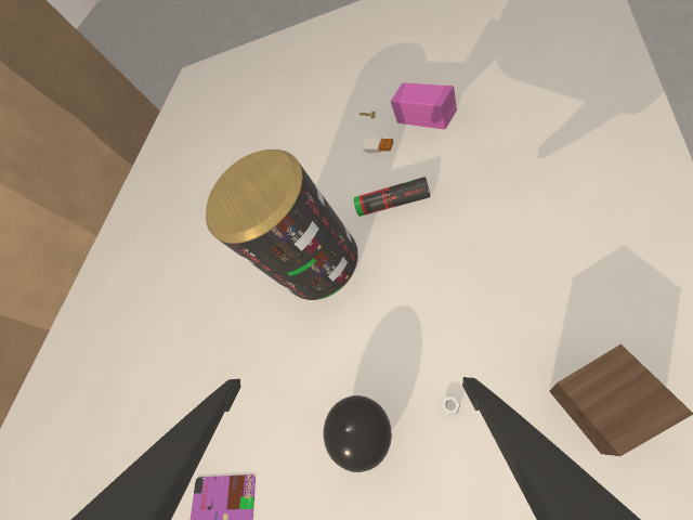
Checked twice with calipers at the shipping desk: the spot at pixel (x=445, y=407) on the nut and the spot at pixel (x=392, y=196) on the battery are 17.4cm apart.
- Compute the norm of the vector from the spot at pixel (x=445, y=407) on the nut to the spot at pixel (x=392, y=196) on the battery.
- 17.4cm
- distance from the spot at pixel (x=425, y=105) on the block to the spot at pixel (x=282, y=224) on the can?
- Roughly 20.2cm
